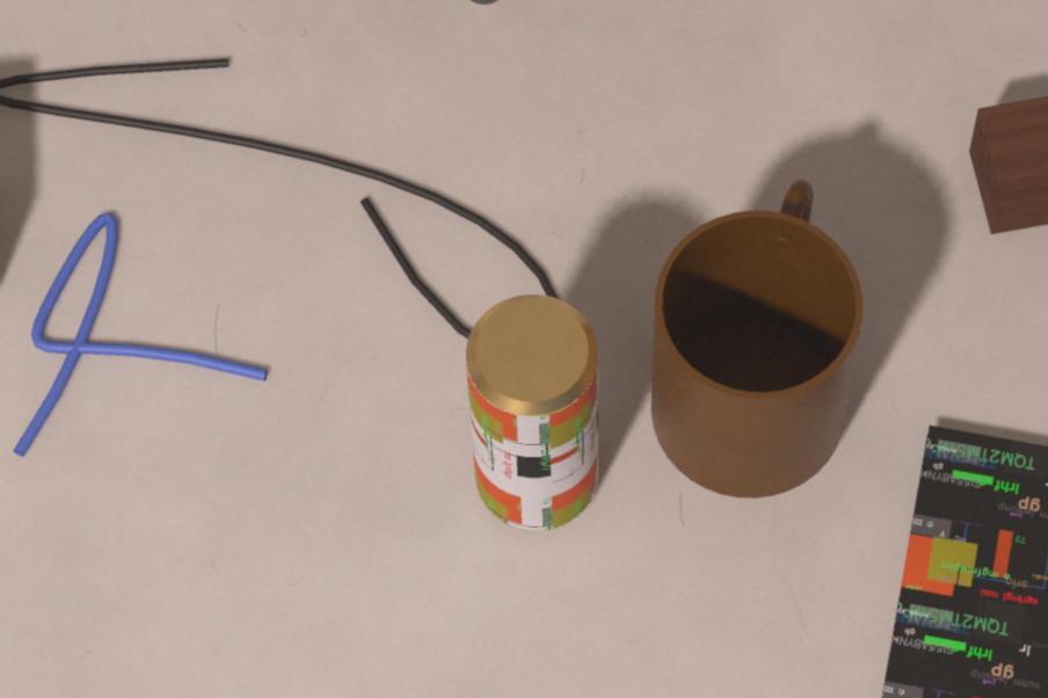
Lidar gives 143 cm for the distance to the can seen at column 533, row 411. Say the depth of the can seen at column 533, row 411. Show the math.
Depth = 143.0 cm (as stated)
Answer: 143.0 cm
